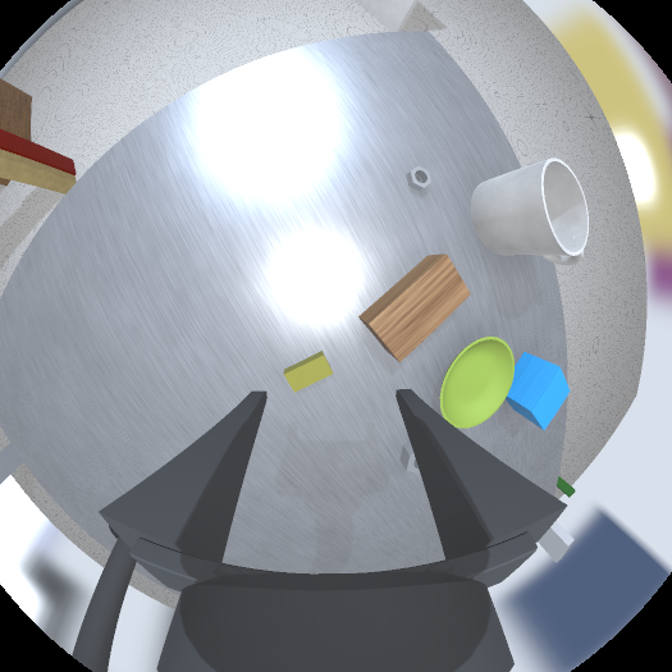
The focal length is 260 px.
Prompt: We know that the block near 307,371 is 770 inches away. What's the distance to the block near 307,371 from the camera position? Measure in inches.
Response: About 8 inches, going by the photo. Is 770 inches a typo?

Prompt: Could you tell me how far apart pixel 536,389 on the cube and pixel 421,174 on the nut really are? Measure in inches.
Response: 10 inches

